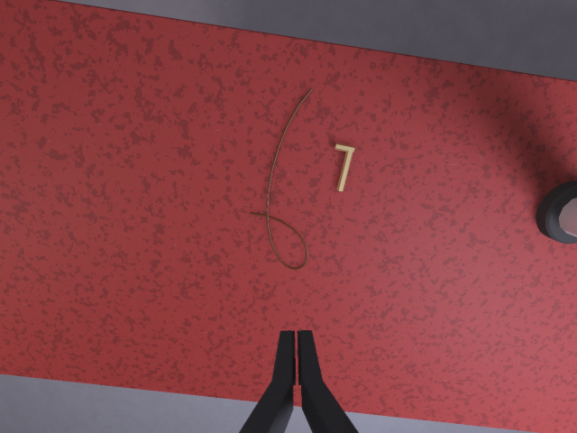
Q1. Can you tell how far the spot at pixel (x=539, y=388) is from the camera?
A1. 21 inches

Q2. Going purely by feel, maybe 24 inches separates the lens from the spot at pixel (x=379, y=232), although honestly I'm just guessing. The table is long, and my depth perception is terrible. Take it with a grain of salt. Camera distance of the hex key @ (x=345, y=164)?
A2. 16 inches

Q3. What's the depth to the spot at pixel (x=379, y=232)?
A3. 17 inches

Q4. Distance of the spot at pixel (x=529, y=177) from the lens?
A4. 16 inches

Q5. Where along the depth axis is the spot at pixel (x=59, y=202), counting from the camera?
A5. 17 inches

